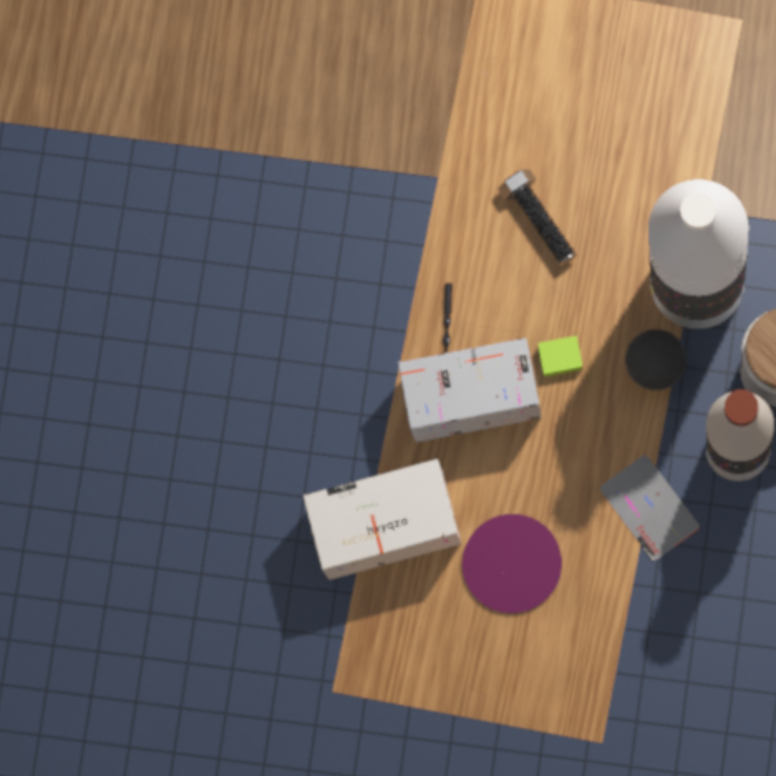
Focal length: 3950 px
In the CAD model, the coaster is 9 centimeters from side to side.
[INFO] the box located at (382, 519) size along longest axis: 13 centimeters
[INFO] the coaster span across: 9 centimeters
